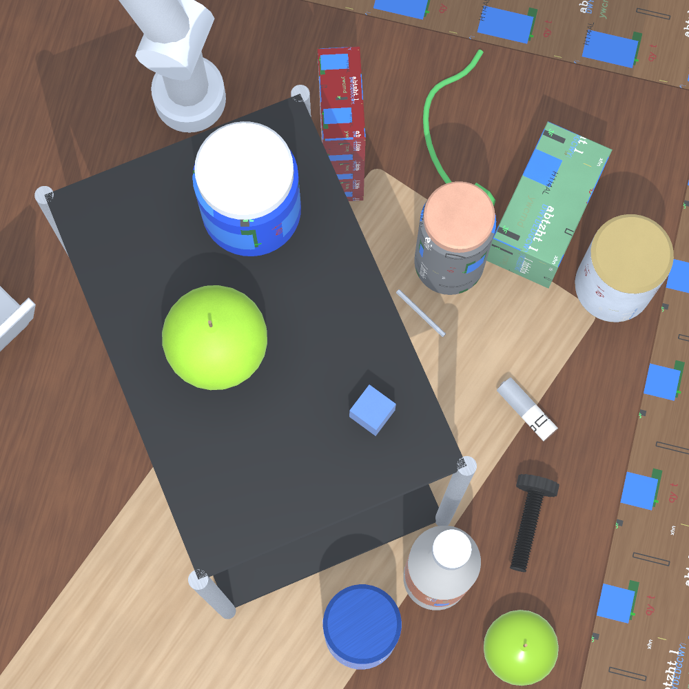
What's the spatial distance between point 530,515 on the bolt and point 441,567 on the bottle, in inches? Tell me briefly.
Approximately 8.7 inches.
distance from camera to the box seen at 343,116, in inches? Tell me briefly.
I'd say 55 inches.
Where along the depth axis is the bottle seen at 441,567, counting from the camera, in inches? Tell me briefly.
Roughly 49.5 inches.
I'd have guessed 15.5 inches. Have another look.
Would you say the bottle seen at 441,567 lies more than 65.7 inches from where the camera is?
Nope
